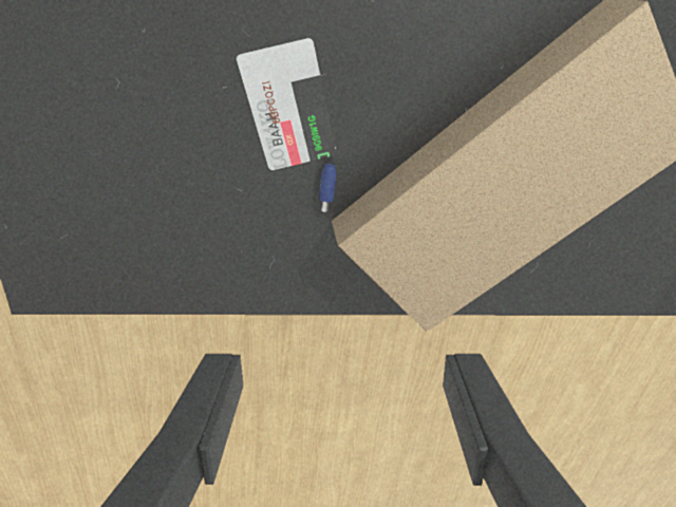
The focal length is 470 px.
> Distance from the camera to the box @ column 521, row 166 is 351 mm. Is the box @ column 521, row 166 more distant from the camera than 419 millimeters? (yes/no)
No
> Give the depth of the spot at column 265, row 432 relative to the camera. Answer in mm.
1483
